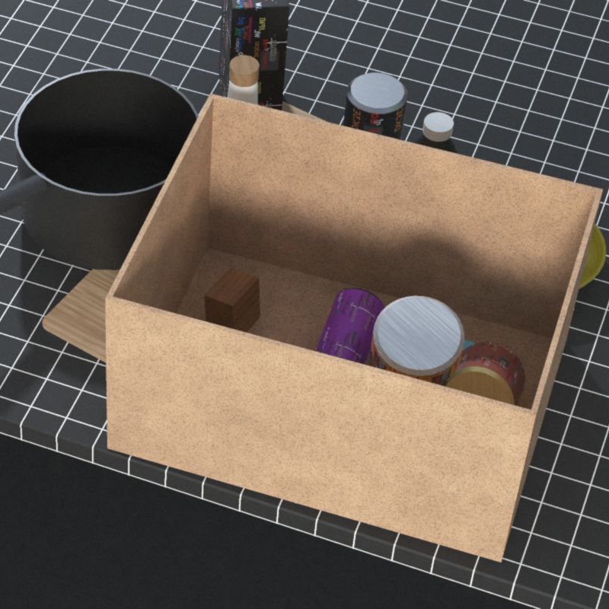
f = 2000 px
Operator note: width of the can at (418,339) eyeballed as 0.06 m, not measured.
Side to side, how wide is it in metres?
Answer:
0.08 m
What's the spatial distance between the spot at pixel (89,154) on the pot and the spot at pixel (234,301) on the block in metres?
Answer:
0.34 m
